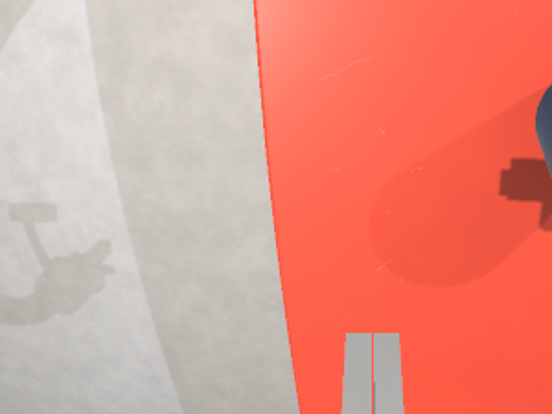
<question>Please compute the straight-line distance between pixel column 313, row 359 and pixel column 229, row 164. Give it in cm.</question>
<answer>66.4cm.</answer>
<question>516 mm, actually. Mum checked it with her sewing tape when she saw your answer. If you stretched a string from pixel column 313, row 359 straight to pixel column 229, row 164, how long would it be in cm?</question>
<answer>51.6cm.</answer>
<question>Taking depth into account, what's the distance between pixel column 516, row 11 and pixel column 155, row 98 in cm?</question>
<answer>61.3cm.</answer>
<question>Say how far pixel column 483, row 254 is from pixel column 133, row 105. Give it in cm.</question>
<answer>60.9cm.</answer>
